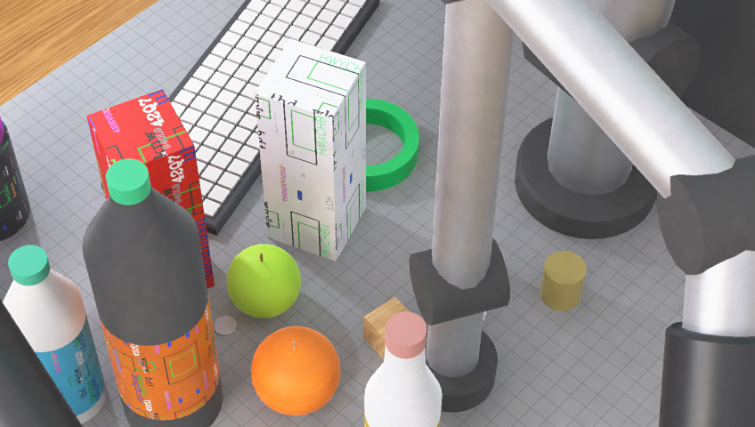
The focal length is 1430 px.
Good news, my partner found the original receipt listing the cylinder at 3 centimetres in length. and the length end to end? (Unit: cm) 3 centimeters end to end.
